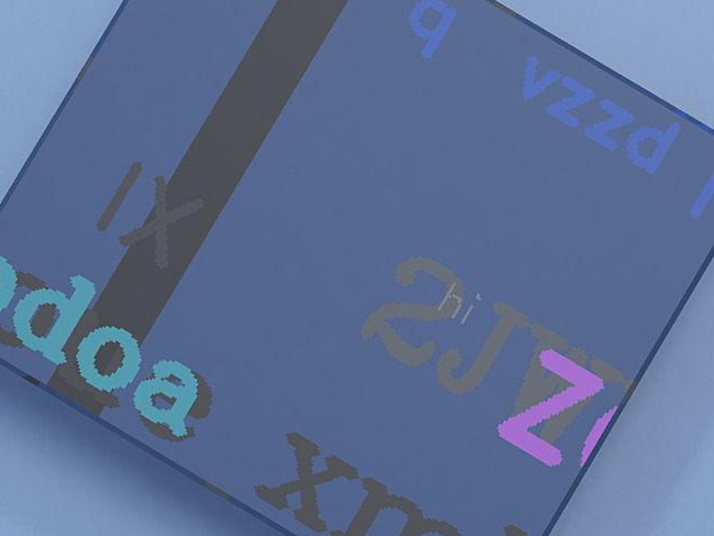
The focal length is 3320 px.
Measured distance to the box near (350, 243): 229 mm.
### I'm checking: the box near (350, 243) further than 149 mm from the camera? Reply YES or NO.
YES

